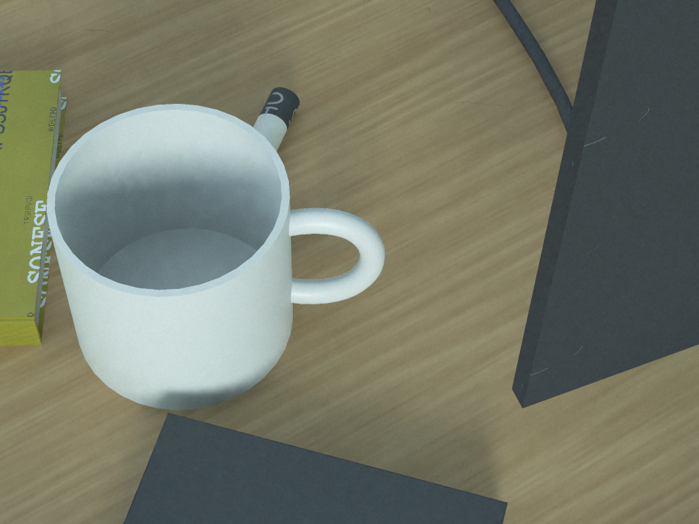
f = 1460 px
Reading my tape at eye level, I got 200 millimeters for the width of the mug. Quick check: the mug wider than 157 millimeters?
Yes
